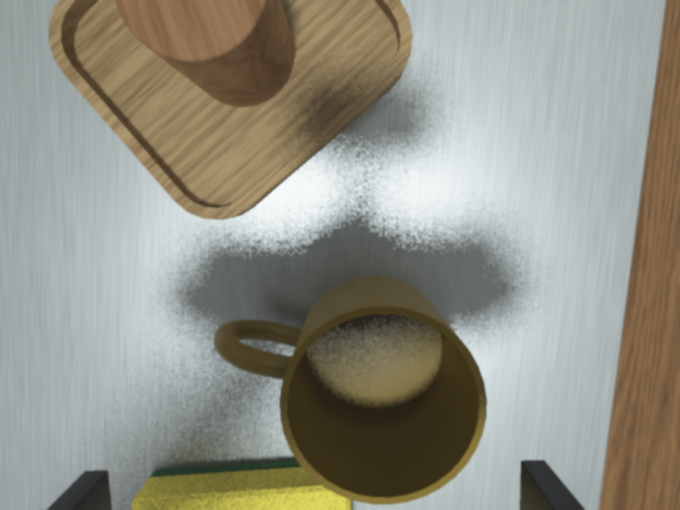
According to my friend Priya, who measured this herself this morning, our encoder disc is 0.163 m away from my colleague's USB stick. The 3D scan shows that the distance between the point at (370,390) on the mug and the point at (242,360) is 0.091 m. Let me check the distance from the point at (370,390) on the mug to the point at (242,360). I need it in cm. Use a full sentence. A string stretched from the point at (370,390) on the mug to the point at (242,360) would measure 9.1cm.
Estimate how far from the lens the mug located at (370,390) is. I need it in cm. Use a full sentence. The mug located at (370,390) has a depth from the camera of 24.9cm.
